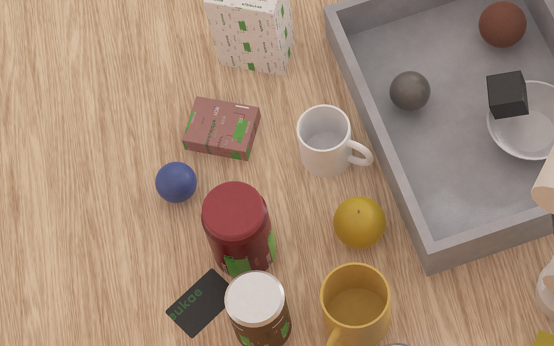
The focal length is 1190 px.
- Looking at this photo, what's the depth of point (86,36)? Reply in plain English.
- That's 1.77 metres.
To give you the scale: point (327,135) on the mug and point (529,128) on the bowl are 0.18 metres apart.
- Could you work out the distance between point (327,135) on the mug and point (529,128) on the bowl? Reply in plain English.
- Straight line: 0.18 metres.
